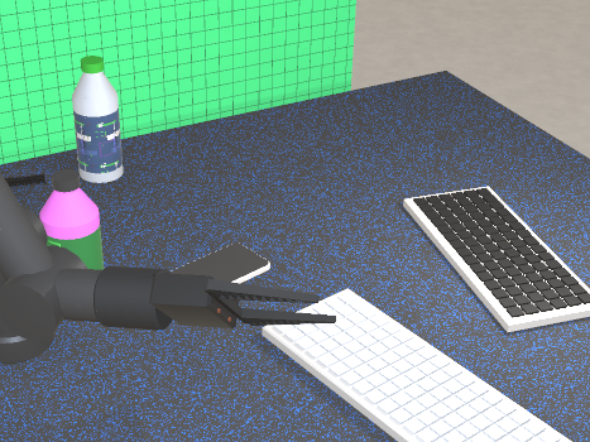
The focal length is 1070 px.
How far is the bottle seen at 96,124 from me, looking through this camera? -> 57.4 inches
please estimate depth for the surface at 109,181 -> 59.3 inches
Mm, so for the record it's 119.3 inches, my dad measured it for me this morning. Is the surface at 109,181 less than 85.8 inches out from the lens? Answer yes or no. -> no
